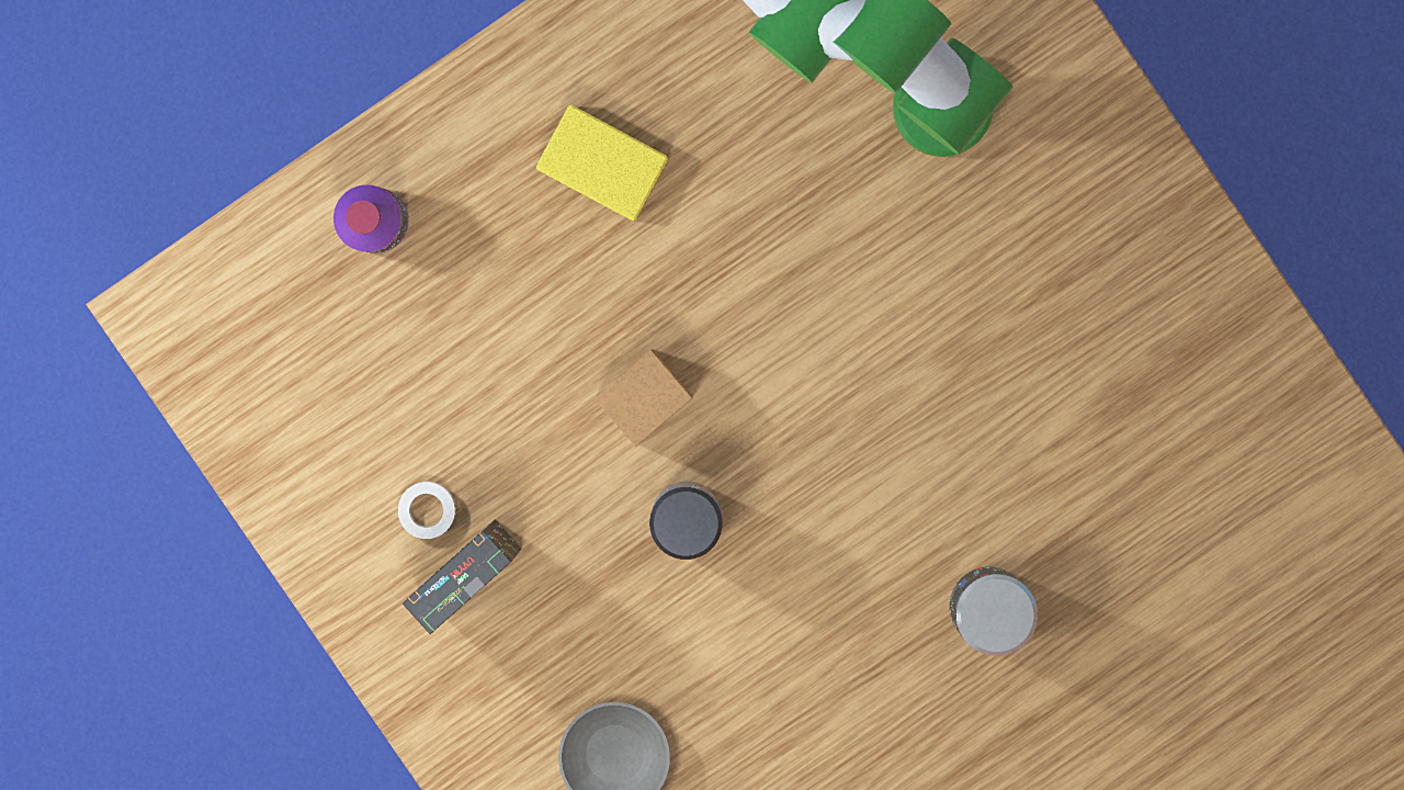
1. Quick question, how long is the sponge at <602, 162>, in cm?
10 centimeters.
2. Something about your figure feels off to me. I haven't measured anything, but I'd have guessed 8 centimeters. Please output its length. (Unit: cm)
10 centimeters.
